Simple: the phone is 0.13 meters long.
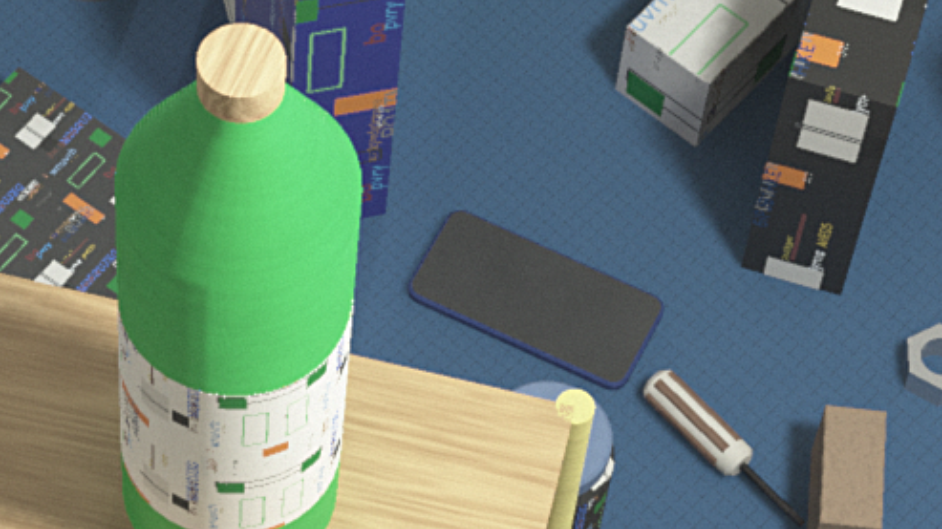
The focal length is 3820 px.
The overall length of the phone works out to 0.13 meters.
